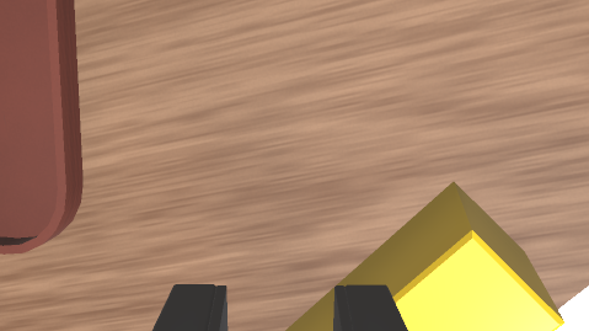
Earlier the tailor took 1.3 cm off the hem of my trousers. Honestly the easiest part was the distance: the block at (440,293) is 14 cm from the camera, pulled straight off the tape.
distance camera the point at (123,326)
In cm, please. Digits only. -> 21.2
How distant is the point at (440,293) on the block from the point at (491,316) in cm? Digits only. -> 1.3
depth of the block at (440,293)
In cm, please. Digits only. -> 14
